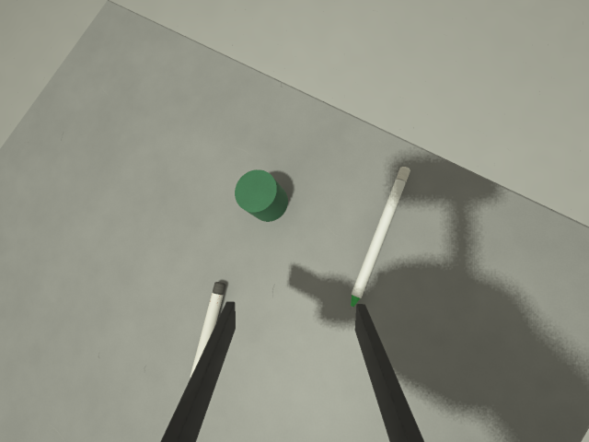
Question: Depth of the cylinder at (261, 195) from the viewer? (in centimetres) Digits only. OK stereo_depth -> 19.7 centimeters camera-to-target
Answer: 19.7

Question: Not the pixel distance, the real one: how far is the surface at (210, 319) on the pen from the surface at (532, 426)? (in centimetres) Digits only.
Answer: 18.7

